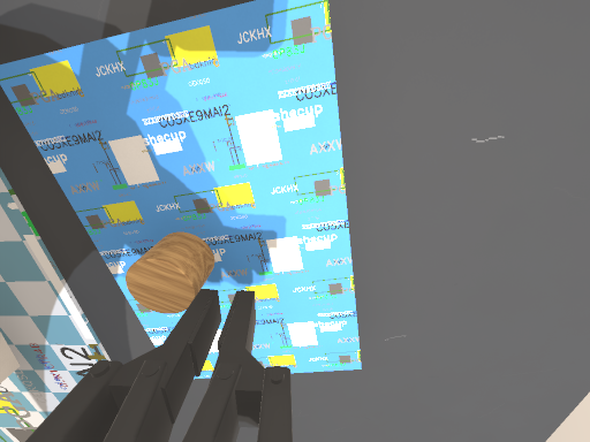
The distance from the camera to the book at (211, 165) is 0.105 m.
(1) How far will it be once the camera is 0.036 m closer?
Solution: 0.069 m
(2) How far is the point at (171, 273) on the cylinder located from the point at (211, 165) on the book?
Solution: 0.049 m
